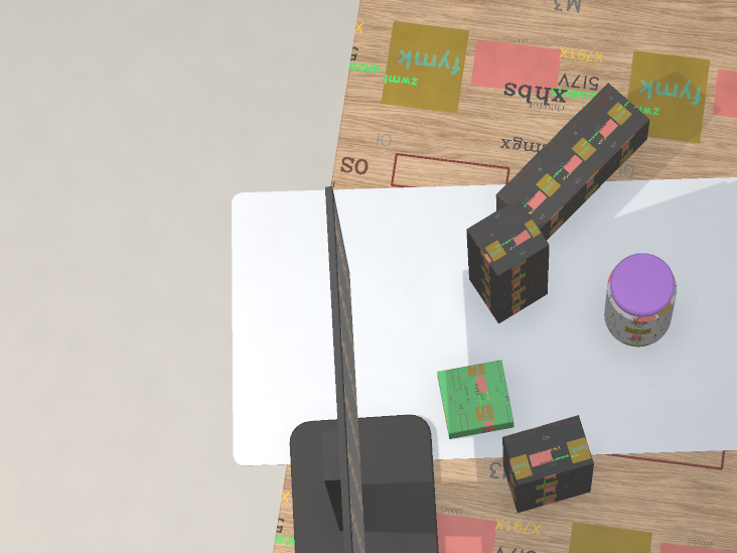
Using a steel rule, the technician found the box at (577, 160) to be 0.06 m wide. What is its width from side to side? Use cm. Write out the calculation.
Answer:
Real span: about 6.0 cm (as stated)
No estimate is needed, so the answer is 6.0 cm.
